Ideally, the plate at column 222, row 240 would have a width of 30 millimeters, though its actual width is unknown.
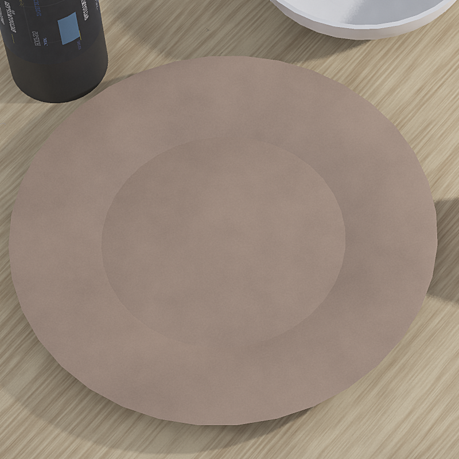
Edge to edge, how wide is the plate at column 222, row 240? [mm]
242 mm
